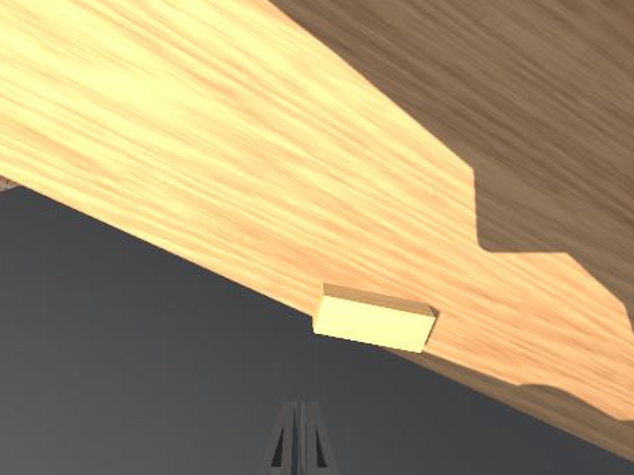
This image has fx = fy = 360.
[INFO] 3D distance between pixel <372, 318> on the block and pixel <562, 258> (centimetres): 9.8
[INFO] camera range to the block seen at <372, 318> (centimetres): 17.3
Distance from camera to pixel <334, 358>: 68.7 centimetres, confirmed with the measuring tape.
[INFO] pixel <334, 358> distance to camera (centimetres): 68.7
